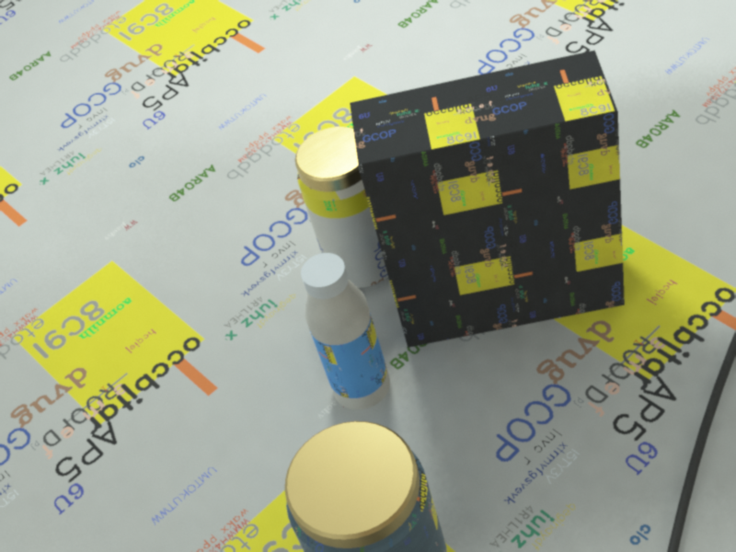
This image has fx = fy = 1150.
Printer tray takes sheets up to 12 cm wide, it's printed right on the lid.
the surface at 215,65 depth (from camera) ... 116.4 cm
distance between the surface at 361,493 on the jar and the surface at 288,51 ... 60.4 cm
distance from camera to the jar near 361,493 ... 67.4 cm
